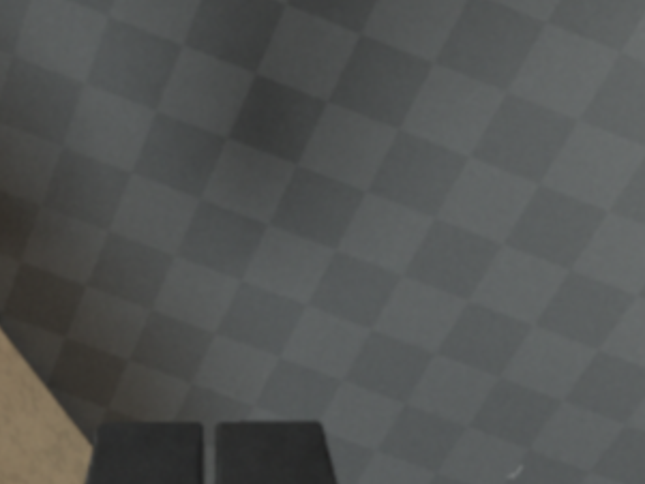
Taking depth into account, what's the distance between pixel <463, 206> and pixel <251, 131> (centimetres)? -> around 2.4 cm
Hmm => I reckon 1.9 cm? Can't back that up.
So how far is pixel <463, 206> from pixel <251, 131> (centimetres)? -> around 2.4 cm
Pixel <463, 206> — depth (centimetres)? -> around 14.3 cm
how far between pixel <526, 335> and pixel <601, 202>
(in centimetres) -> around 1.8 cm
